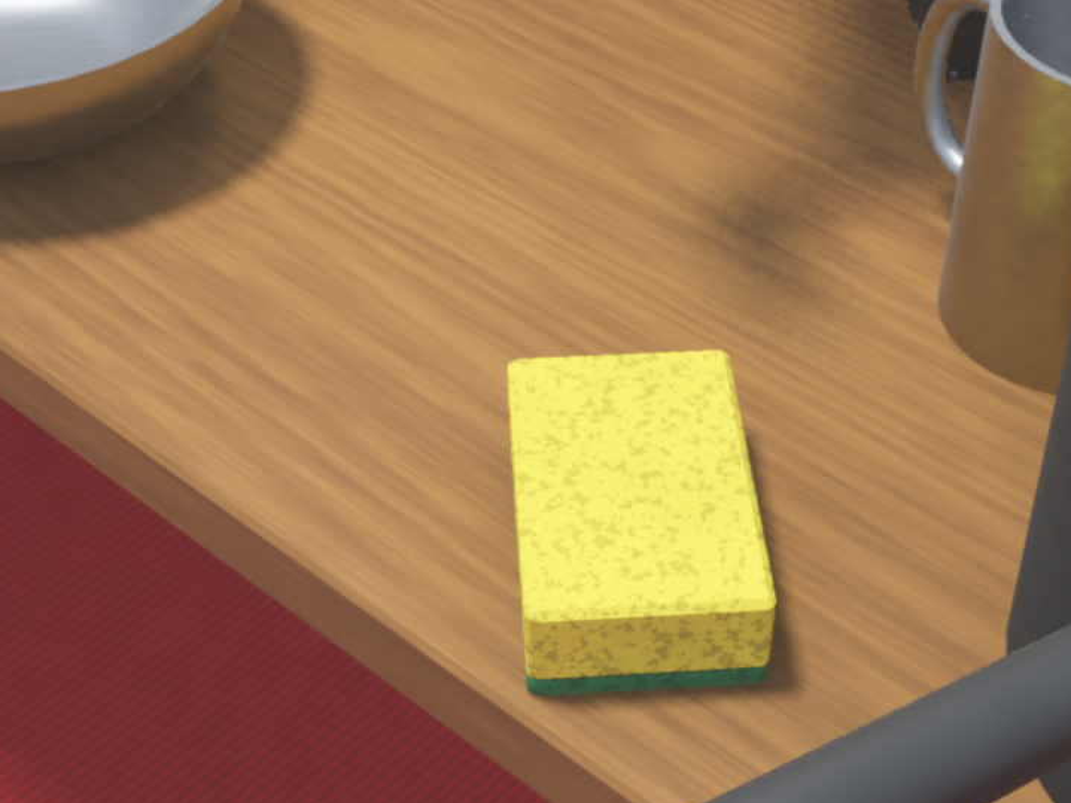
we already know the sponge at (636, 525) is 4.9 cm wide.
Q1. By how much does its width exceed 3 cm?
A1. 1.9 cm.

